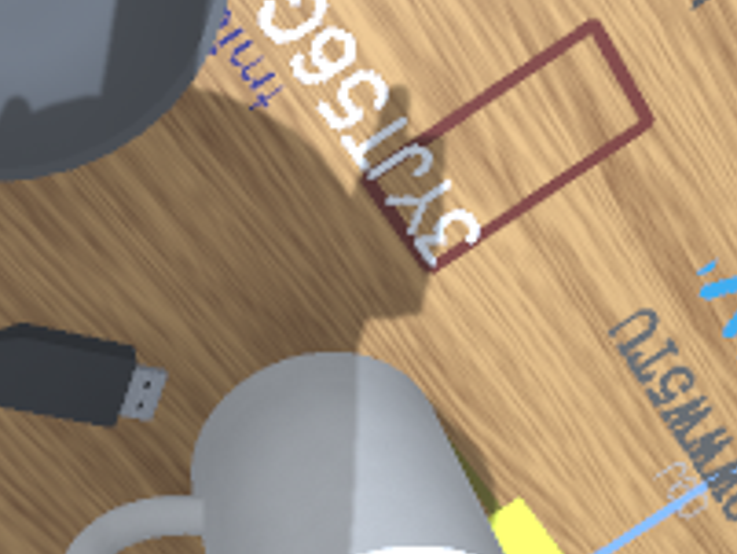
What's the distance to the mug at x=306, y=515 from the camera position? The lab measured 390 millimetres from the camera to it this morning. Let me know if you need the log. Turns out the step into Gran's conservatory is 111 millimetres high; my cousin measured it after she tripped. 390 millimetres.
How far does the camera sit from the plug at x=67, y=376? 430 millimetres.
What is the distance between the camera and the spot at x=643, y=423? 497 millimetres.
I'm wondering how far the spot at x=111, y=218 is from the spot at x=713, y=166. 183 millimetres.
